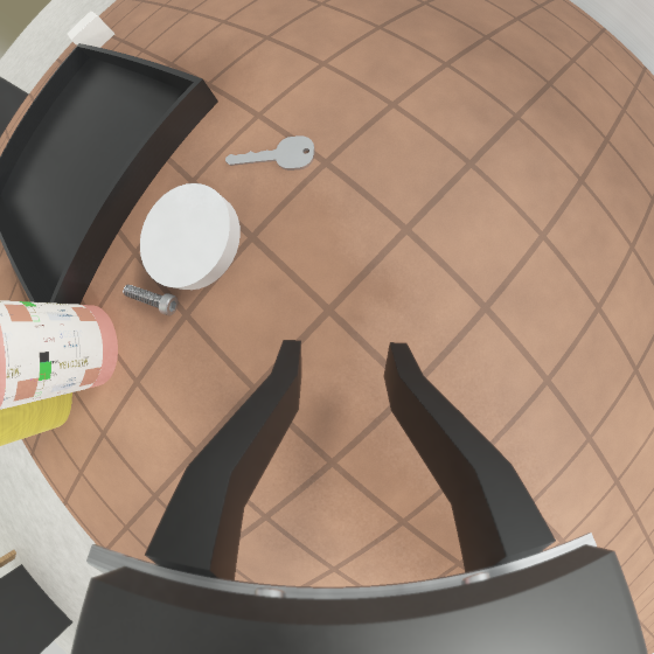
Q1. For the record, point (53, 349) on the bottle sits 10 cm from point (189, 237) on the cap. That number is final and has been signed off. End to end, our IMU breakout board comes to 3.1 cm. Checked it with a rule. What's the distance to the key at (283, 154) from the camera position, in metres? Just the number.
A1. 0.164

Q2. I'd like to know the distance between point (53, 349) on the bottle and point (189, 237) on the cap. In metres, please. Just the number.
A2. 0.1

